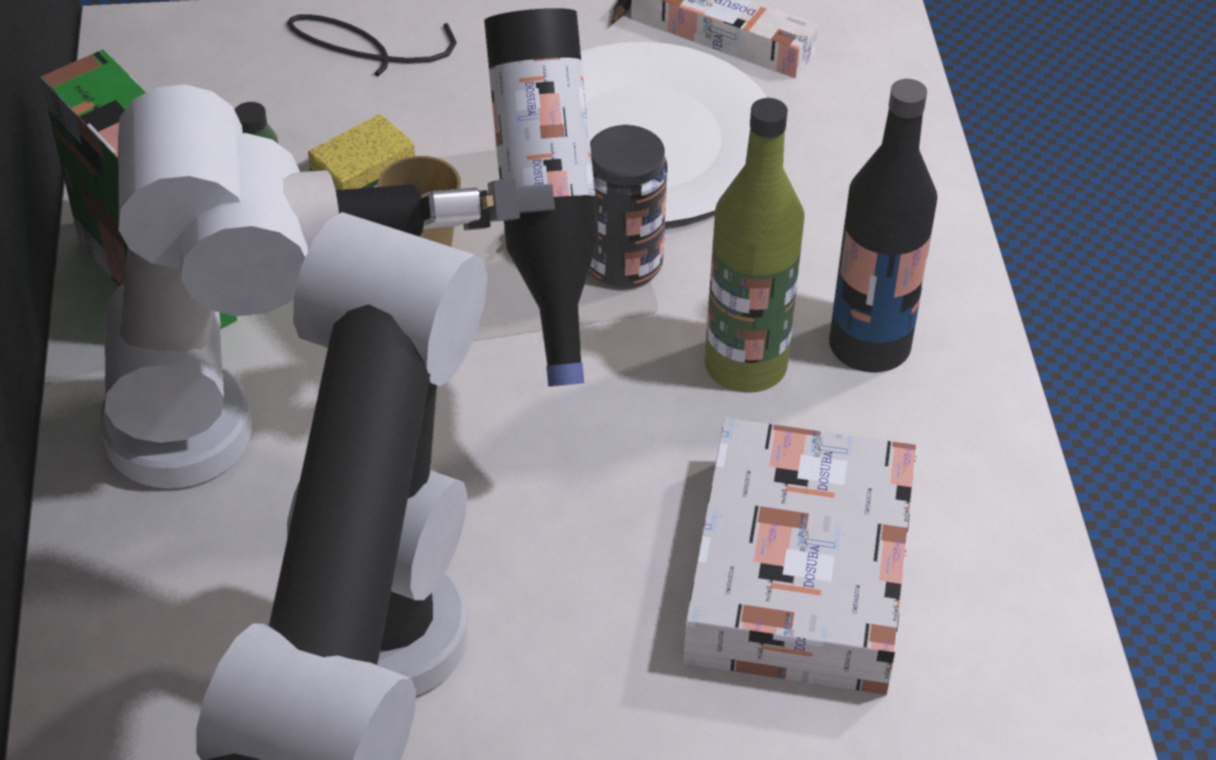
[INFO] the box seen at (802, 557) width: 0.16 m
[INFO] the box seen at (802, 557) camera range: 1.75 m
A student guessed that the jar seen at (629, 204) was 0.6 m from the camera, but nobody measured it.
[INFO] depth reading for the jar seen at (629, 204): 1.94 m
